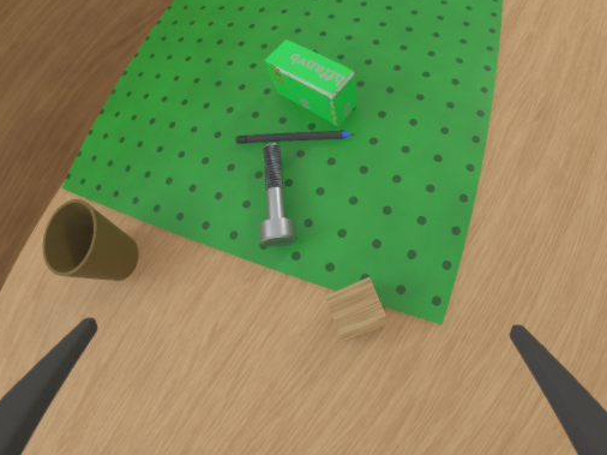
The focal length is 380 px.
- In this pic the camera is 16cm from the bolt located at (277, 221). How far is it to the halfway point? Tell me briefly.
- That would be 8cm.
